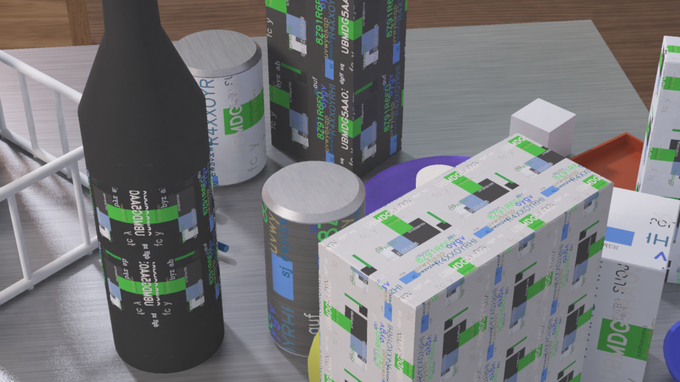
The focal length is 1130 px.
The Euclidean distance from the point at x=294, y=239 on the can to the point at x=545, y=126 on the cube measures 313 millimetres.
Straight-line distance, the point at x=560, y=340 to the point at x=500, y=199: 102 millimetres.
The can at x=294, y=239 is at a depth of 704 millimetres.
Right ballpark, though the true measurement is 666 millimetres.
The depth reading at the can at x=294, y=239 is 666 millimetres.
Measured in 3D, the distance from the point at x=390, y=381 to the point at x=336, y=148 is 382 millimetres.
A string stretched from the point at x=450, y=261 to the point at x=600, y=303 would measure 168 millimetres.
